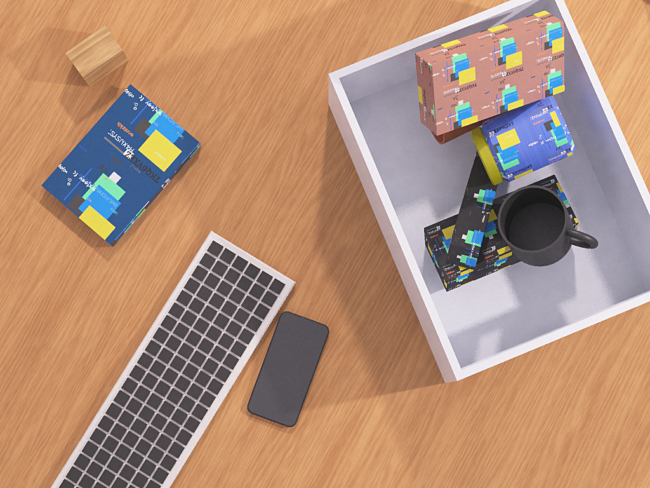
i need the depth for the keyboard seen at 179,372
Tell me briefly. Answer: 1.77 m from the camera.
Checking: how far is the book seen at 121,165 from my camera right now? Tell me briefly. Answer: 1.8 m from the camera.
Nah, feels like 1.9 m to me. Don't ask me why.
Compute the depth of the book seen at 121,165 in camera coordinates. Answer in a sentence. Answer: The book seen at 121,165 sits about 1.8 m away.
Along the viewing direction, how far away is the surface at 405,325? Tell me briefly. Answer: Estimated at 1.79 m.
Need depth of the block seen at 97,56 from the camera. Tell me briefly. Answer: 1.78 m.
